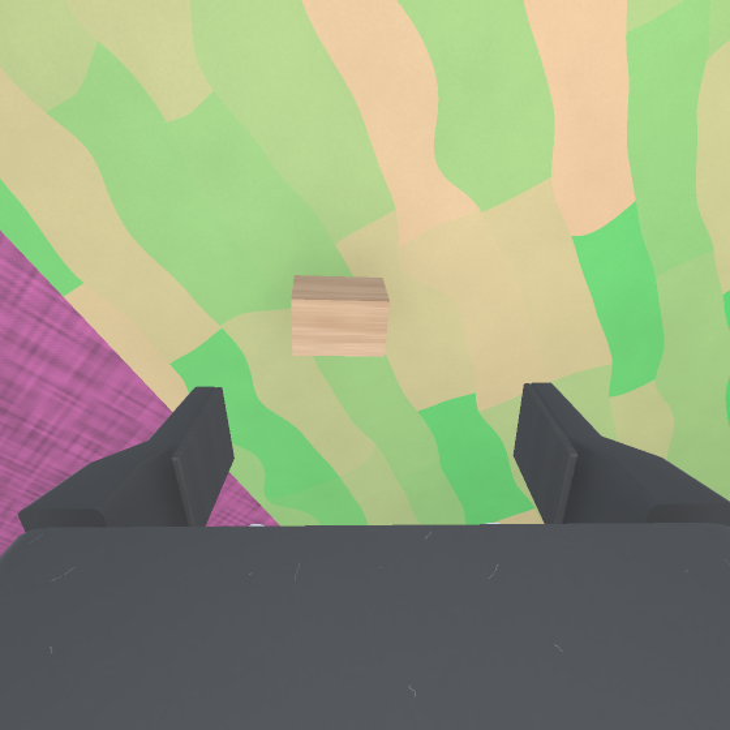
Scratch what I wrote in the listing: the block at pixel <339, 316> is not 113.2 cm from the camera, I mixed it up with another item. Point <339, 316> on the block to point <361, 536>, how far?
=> Approximately 9.9 cm.
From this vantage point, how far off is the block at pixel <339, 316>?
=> Roughly 15.2 cm.
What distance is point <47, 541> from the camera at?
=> It's roughly 6.2 cm from the lens.
